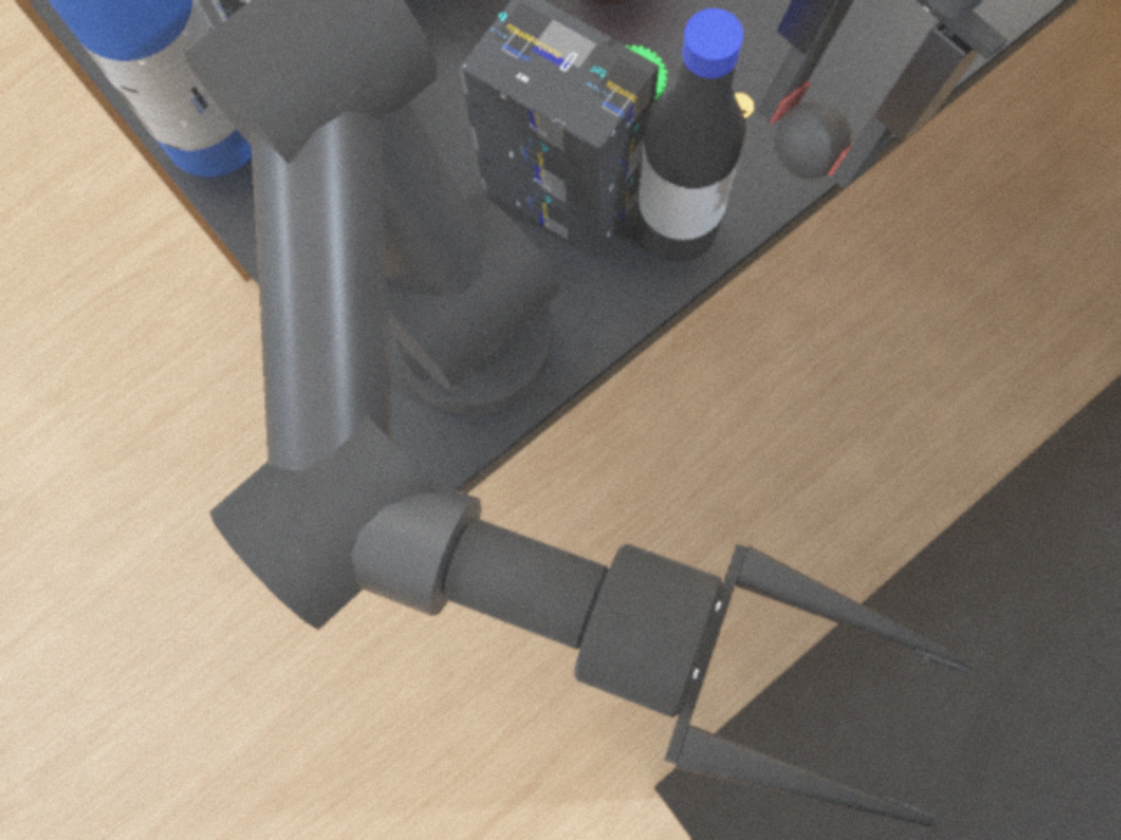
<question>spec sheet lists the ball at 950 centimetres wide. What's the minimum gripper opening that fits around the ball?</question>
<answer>About 4 centimetres, going by the photo. Is 950 centimetres a typo?</answer>
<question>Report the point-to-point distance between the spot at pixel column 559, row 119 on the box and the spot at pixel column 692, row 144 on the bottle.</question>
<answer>Straight line: 8 centimetres.</answer>
